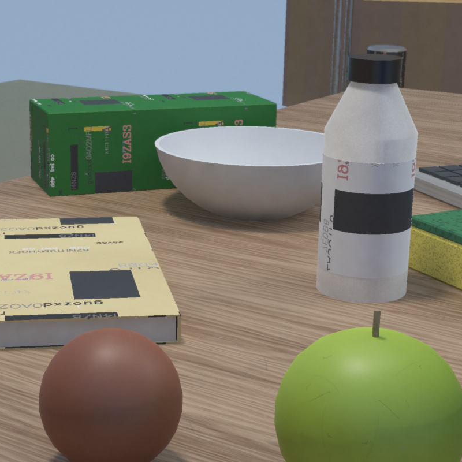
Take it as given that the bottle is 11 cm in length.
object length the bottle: 11 cm.
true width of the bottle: 4.1 cm.
